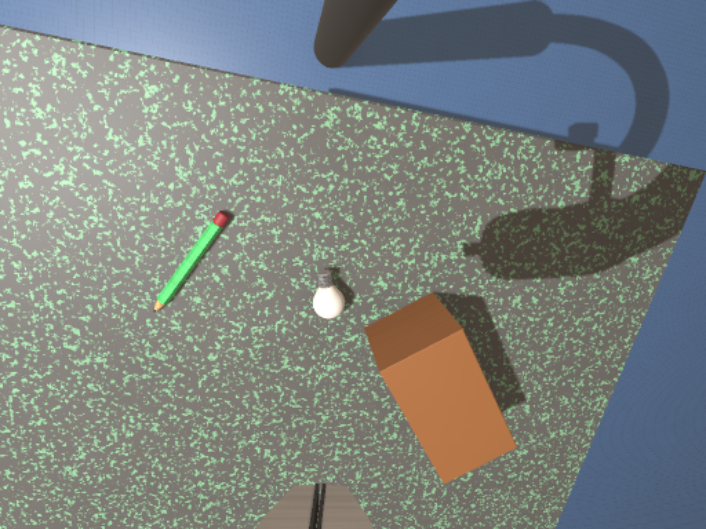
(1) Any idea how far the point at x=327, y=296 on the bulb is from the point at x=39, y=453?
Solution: 0.304 m
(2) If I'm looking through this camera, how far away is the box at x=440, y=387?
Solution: 0.324 m
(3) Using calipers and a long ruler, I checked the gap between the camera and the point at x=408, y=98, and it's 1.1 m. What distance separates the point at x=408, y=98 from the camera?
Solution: 1.1 m
